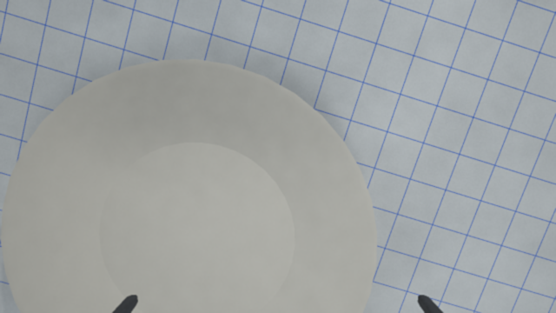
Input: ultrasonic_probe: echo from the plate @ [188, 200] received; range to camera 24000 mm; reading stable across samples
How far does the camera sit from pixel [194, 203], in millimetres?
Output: 200 mm.
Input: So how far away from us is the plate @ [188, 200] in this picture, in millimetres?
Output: I think there's been a mix-up: it looks like 199 mm, not 24000 mm.
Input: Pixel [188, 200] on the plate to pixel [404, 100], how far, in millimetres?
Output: 135 mm.
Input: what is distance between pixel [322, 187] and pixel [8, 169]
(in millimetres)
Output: 181 mm.
